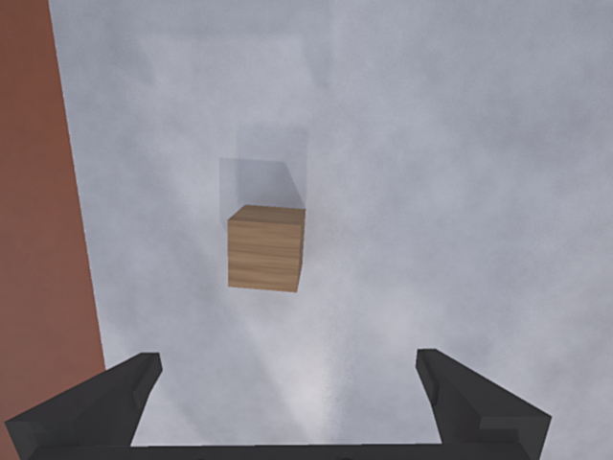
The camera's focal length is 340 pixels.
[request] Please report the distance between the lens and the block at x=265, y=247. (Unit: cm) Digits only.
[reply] 22
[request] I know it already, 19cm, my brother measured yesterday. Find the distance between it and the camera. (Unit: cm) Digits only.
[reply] 19
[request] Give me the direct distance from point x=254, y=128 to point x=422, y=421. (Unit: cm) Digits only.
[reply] 26
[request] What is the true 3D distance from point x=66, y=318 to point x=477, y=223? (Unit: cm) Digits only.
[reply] 131
